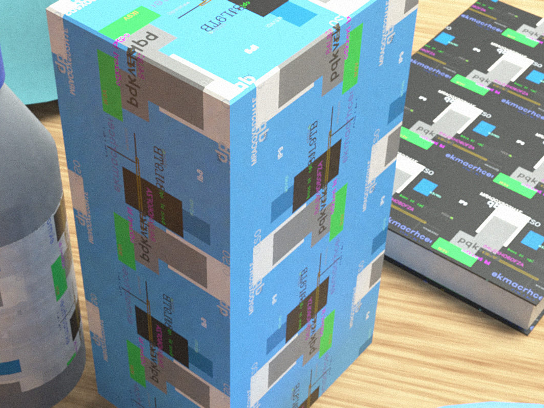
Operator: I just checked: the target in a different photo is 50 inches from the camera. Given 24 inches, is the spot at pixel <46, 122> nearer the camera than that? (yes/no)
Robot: yes
